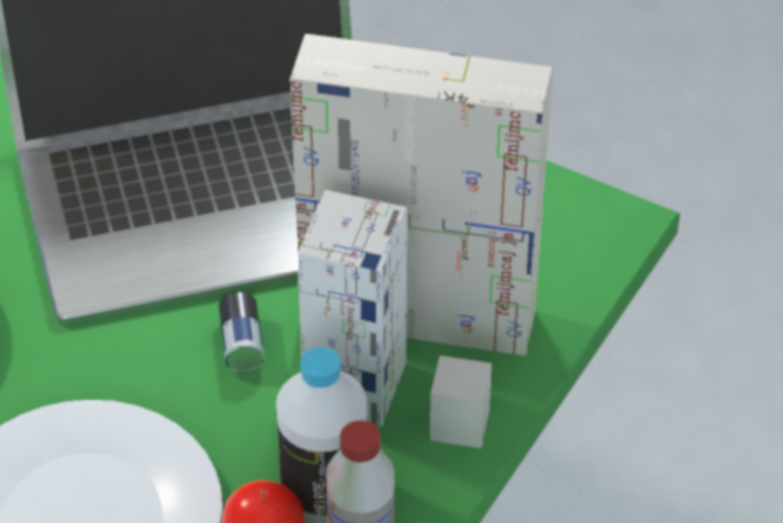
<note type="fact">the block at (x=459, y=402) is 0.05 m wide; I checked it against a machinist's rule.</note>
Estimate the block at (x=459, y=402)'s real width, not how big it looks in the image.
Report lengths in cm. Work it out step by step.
True size ≈ 5.0 cm (from the question)
Answer: 5.0 cm
